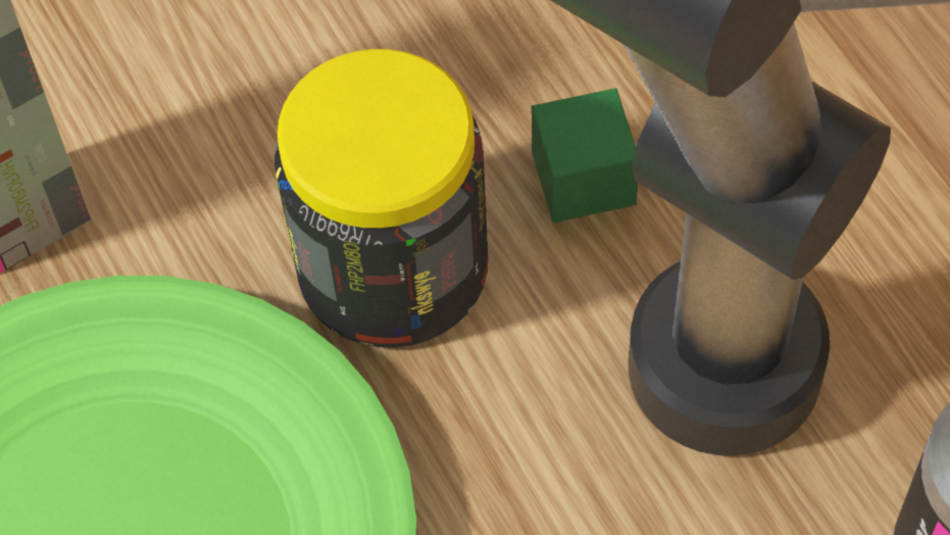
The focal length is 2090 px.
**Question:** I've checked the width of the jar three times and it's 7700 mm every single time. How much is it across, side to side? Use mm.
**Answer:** I think there's been a mix-up: it looks like 79 mm, not 7700 mm.

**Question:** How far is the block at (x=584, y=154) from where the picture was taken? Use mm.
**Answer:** ~879 mm.

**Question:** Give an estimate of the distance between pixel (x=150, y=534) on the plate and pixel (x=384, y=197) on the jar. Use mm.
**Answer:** ~171 mm.

